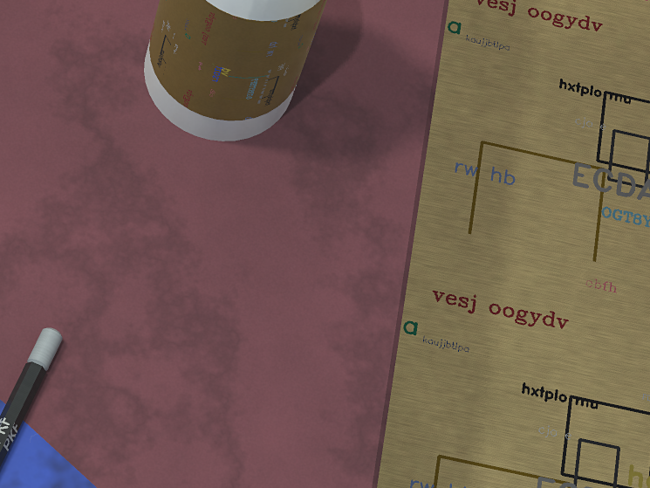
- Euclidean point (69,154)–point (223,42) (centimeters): 7.9
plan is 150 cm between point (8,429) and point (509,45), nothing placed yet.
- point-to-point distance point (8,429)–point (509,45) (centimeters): 104.9
